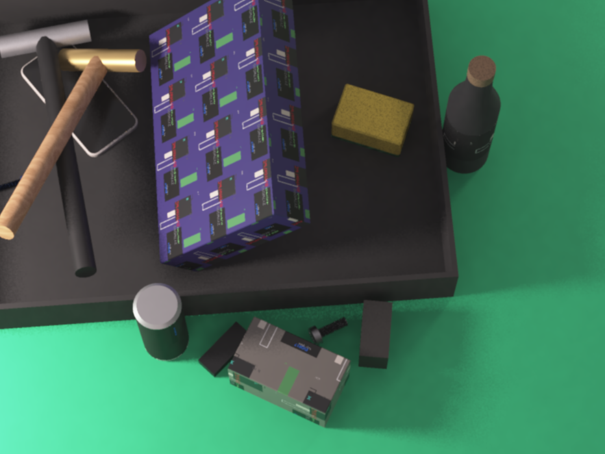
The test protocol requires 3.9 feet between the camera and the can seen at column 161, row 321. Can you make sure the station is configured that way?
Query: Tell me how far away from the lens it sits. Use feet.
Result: roughly 6.1 feet
